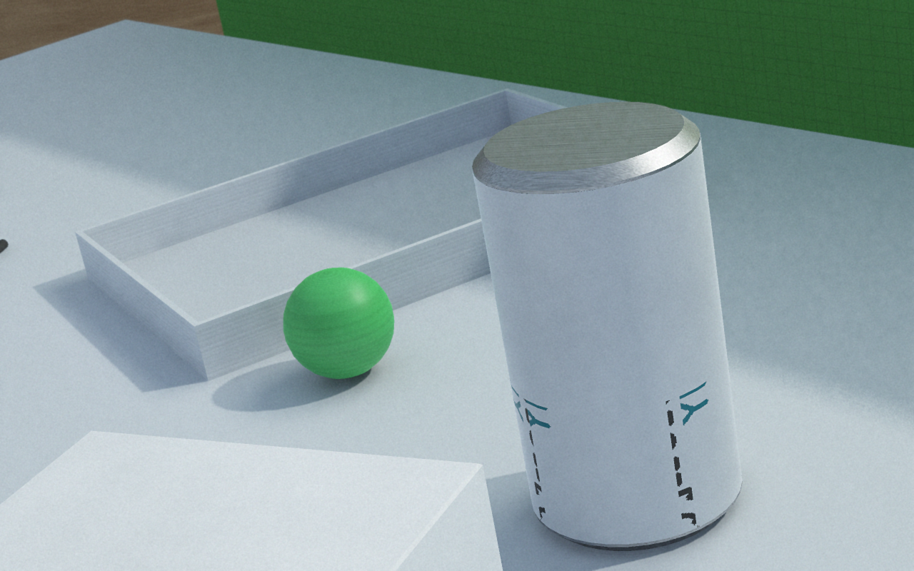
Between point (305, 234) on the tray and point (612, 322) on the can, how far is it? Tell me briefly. The distance from point (612, 322) on the can to point (305, 234) on the tray is 35 cm.
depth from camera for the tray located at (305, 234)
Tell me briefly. The range from the camera to the tray located at (305, 234) is 79.2 cm.
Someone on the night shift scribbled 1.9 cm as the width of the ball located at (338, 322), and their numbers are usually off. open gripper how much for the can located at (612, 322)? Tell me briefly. The span of the can located at (612, 322) from edge to edge is 6.4 cm.
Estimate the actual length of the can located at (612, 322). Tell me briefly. Along its longest axis, the can located at (612, 322) measures 13.3 cm.
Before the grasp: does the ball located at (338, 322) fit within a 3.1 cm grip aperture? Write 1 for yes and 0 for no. 0
